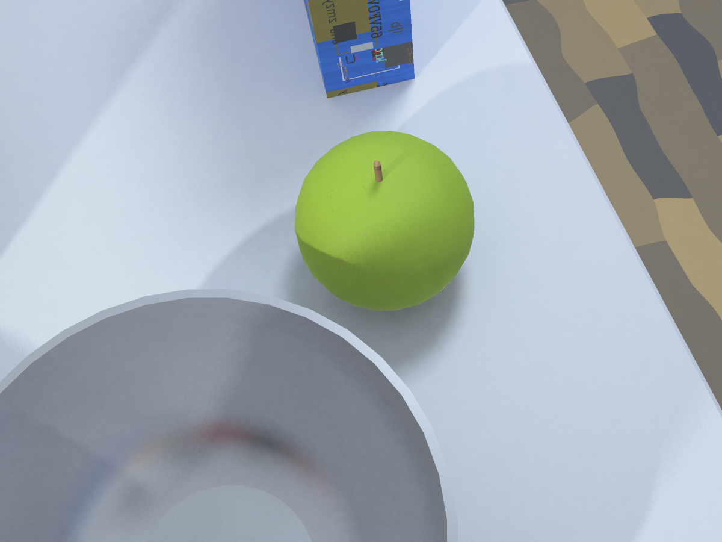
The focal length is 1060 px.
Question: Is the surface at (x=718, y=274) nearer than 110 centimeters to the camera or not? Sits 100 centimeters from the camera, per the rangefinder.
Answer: yes

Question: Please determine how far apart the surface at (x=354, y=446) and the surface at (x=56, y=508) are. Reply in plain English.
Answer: 9 centimeters

